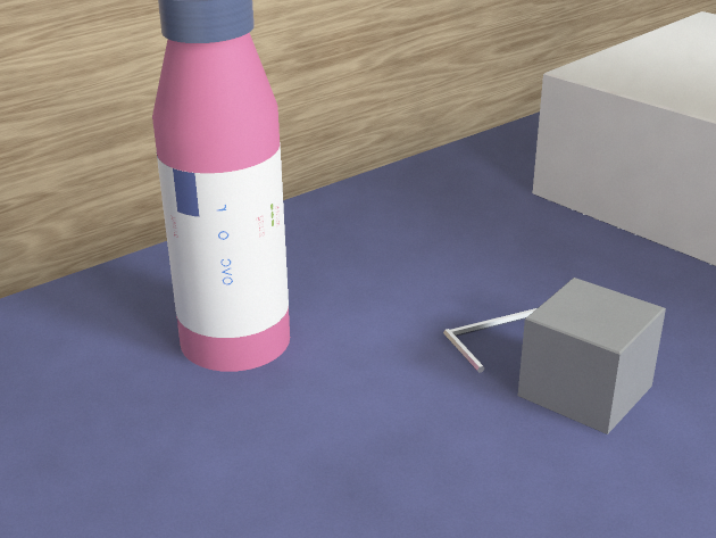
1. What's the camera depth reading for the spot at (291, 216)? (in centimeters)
46.8 cm.
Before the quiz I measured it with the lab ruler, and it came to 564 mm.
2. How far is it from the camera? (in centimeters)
According to the information above, 56.4 cm.
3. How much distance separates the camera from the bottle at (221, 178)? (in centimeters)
That's 39 cm.
